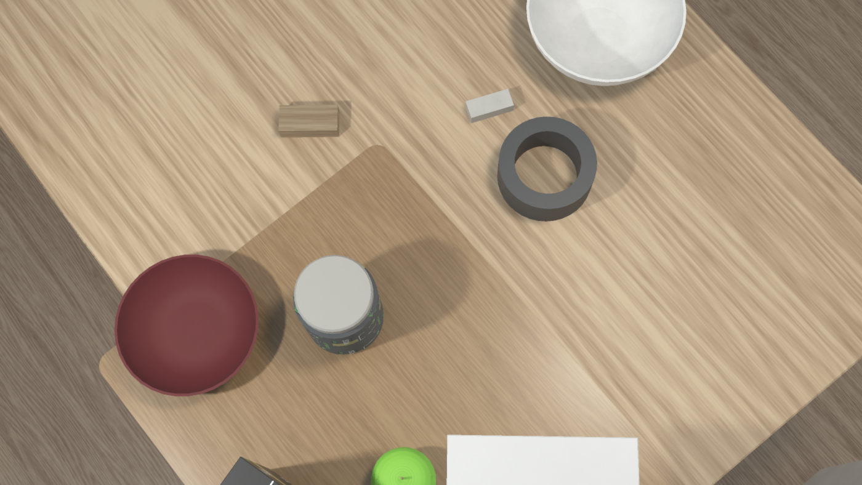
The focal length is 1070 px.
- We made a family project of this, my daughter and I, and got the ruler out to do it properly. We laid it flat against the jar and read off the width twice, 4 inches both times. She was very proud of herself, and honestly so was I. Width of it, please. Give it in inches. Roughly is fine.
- 4 inches.
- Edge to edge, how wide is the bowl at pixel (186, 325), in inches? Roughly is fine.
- About 7 inches.
